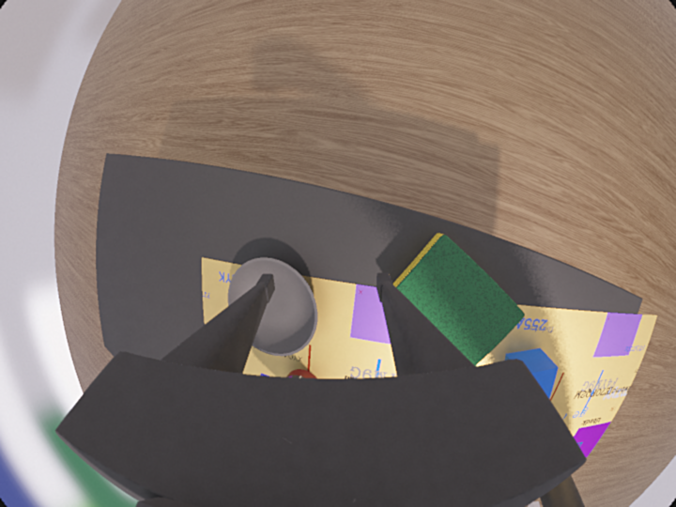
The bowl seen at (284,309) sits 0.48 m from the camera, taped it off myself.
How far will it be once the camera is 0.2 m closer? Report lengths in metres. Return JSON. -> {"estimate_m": 0.28}
